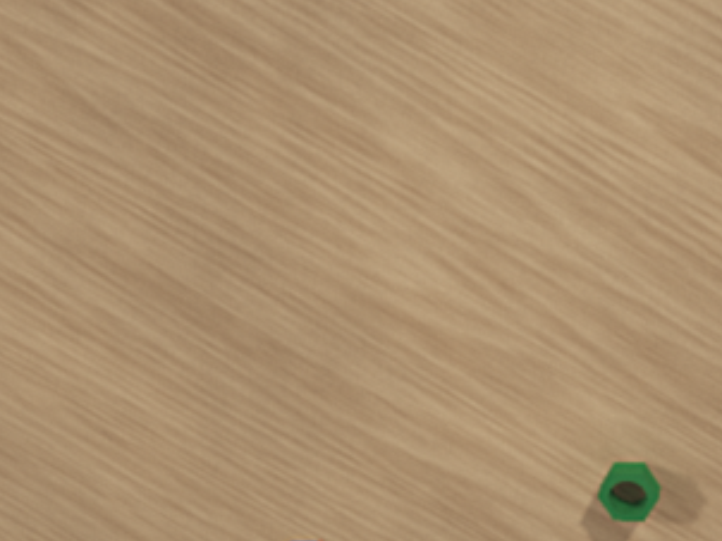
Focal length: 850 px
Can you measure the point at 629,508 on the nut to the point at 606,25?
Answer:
8.2 cm
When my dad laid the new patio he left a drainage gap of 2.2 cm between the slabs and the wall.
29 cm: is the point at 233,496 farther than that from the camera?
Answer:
No
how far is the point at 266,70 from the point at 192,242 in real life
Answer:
3.6 cm
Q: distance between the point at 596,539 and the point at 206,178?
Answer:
9.8 cm
